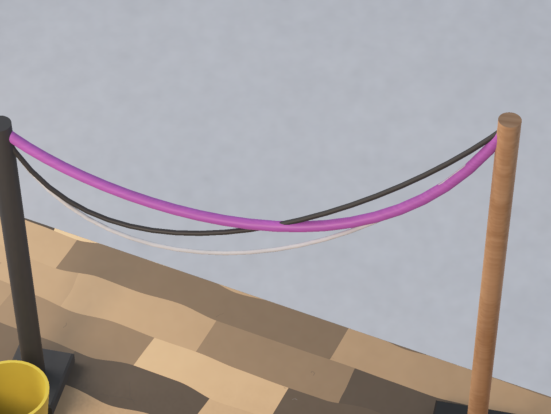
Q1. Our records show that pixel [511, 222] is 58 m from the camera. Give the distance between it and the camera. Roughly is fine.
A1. It looks closer to 3 m, so I'd double-check that 58 m.

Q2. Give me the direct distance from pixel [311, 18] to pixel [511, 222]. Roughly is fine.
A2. 0.6 m

